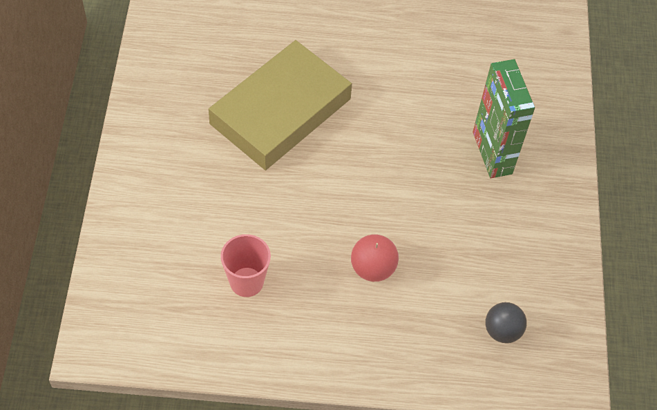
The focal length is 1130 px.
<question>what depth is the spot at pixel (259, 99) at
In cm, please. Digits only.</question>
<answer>172</answer>
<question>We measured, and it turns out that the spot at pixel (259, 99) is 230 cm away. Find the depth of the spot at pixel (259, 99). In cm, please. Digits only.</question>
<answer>230</answer>
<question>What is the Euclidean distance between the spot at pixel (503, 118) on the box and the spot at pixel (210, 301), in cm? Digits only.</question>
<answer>65</answer>
